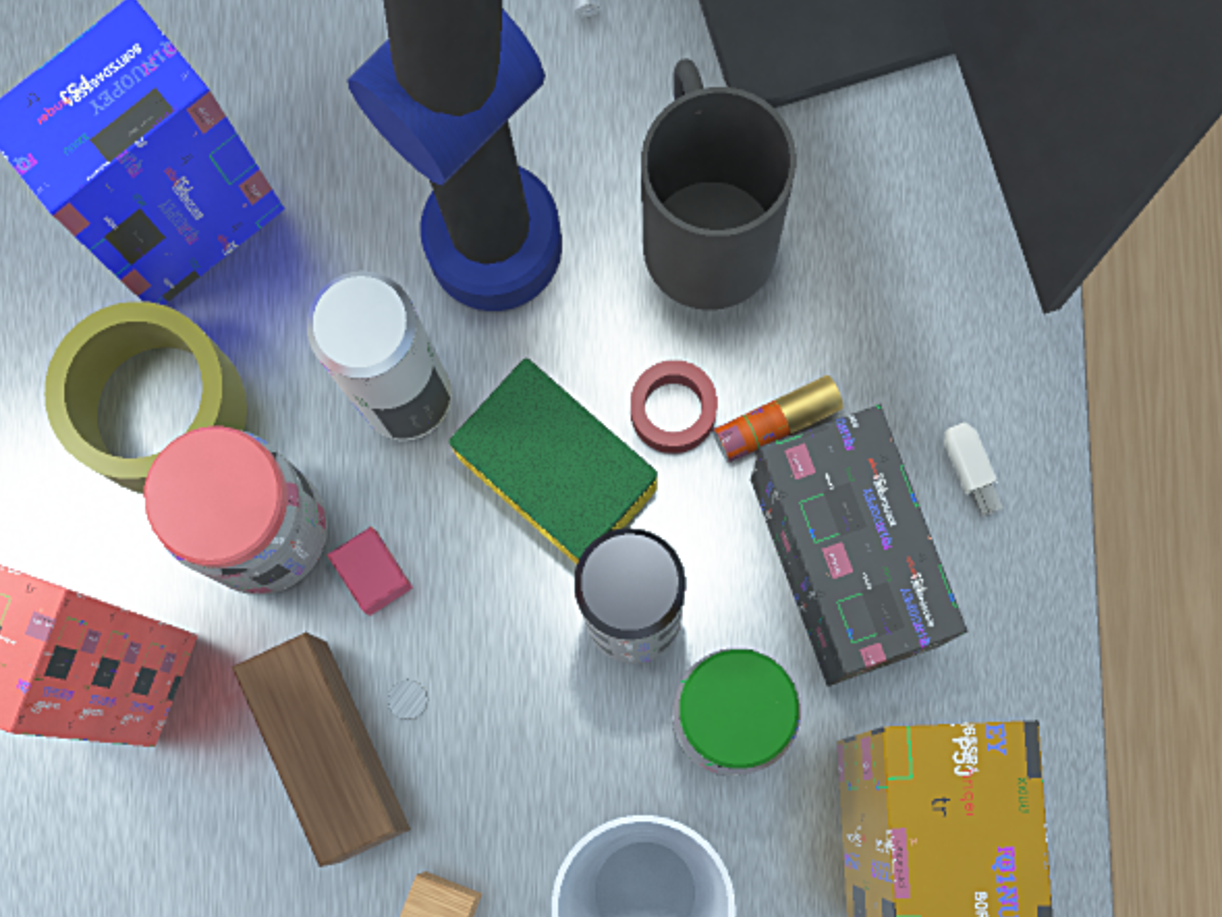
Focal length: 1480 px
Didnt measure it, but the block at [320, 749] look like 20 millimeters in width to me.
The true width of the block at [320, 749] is 49 millimeters.
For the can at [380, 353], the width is 50 millimeters.
